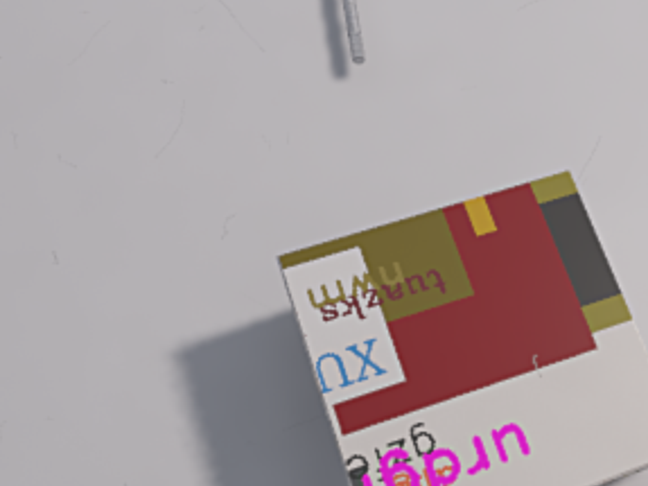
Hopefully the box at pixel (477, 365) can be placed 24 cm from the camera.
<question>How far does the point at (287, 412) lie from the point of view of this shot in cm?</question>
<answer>25.1</answer>
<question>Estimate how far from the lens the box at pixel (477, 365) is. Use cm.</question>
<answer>20.6</answer>
